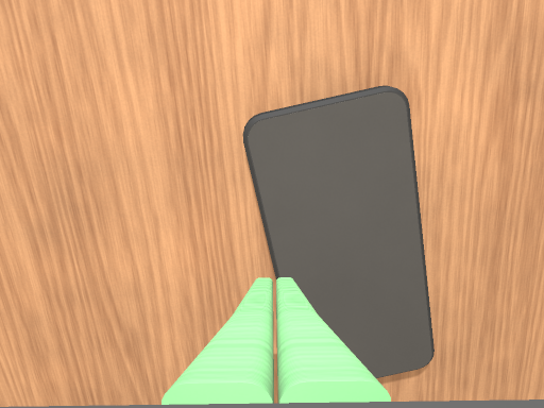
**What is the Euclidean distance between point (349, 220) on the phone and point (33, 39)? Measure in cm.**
14.3 centimeters.

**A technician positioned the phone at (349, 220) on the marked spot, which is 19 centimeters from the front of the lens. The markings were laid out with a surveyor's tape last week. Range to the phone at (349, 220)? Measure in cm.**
19 centimeters.

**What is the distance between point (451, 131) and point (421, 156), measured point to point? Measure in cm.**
1.6 centimeters.

